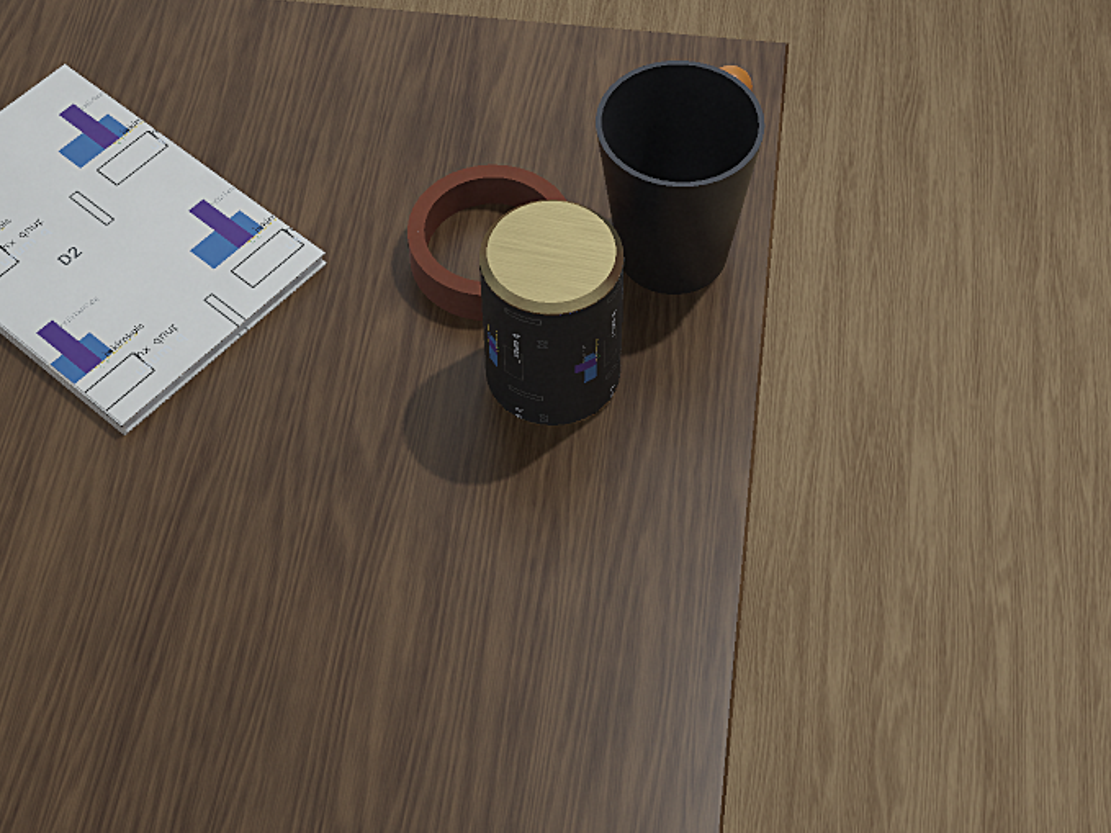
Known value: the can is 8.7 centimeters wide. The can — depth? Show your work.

Real size ≈ 8.7 cm (your figure)
Opposite edges: (483, 312), (620, 312)
Apparent size = 620 − 483 = 137 px
Focal length ≈ 2110 px
Depth = focal length × real size ÷ apparent size = 2110 × 8.7 ÷ 137 = 134.0 cm
